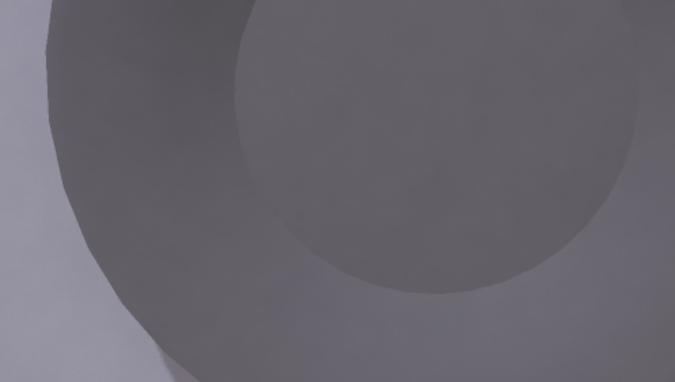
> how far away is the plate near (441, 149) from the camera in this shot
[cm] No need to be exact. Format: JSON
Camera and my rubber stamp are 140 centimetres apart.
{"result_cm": 18}
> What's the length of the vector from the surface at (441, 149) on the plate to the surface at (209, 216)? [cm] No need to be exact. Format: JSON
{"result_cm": 5}
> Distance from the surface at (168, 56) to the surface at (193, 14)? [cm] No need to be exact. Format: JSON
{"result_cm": 1}
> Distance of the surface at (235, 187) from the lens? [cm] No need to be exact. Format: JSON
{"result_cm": 18}
